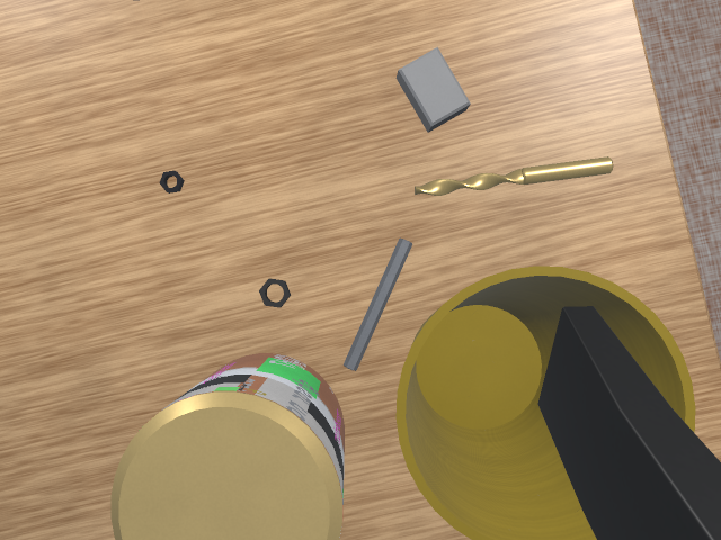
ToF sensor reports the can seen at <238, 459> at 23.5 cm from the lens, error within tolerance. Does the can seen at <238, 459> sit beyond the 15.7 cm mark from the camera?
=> Yes
